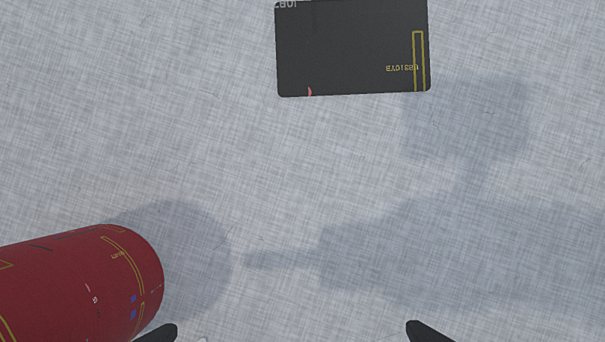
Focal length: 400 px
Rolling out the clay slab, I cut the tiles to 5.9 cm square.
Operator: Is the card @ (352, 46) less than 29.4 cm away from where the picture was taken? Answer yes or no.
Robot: Yes.
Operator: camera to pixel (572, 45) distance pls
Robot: Approximately 22.2 cm.
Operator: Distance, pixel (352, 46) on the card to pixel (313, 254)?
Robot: ~11.9 cm
